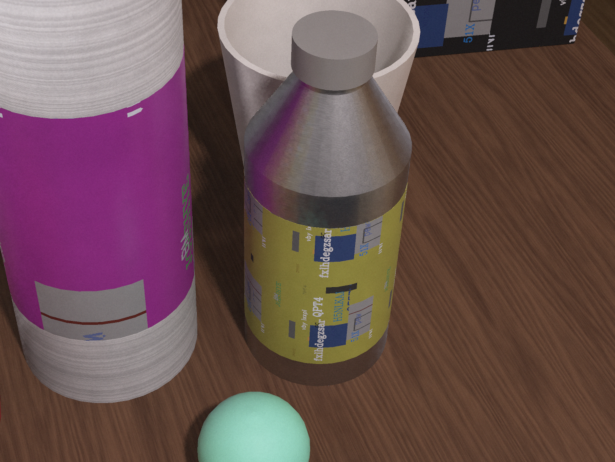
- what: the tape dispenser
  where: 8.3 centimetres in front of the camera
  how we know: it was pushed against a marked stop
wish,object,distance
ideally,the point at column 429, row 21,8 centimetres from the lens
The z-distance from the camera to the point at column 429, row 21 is 63 centimetres.
